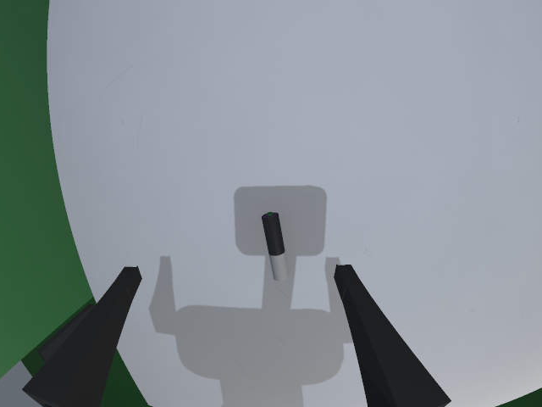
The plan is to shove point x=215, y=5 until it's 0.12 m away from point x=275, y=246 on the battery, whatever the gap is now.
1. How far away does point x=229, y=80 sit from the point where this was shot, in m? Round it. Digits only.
0.15
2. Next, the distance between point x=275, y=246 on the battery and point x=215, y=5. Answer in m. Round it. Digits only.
0.16
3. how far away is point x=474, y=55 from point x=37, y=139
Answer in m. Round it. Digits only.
0.68
